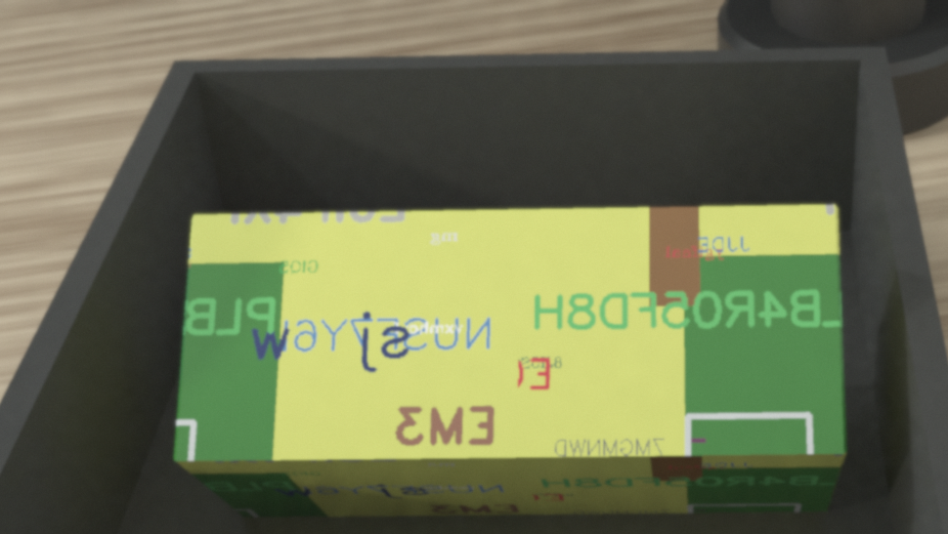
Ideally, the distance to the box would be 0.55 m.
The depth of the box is 0.471 m.
